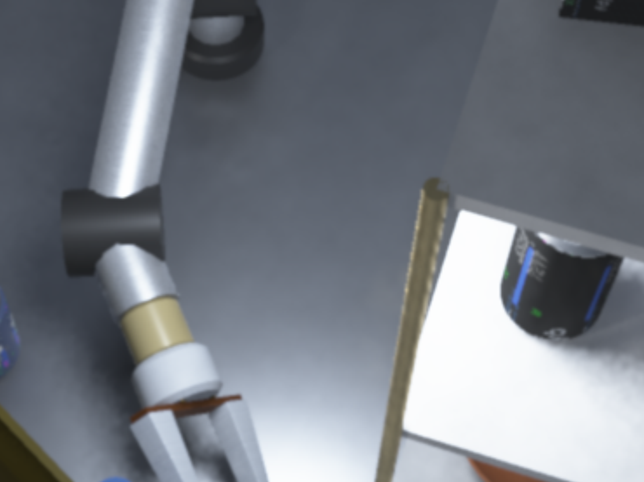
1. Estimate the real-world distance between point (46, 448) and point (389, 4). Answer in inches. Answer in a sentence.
It comes to 21.2 inches.
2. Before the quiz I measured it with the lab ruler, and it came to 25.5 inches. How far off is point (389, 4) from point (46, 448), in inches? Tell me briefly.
Based on your figure, 25.5 inches.
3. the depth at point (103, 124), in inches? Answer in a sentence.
It's 54.5 inches away.
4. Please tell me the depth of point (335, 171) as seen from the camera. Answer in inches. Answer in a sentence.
That's 63.5 inches.
